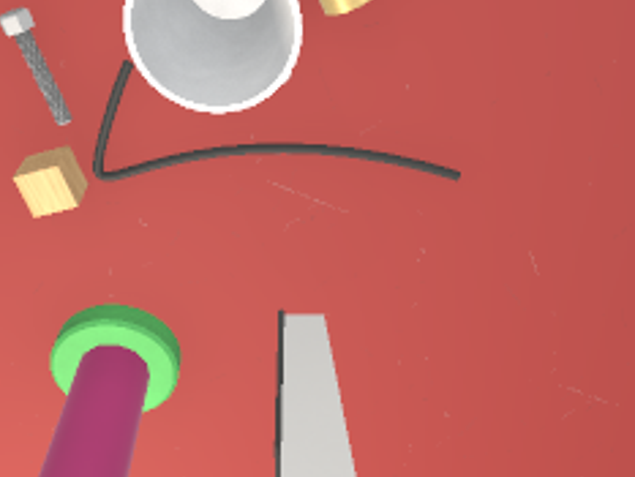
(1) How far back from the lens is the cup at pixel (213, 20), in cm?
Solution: 41
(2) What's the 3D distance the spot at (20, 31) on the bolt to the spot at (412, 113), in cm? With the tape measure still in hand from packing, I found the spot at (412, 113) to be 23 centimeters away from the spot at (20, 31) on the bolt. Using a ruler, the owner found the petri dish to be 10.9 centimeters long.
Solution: 23
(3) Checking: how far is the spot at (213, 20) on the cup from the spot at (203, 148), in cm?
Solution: 8.4
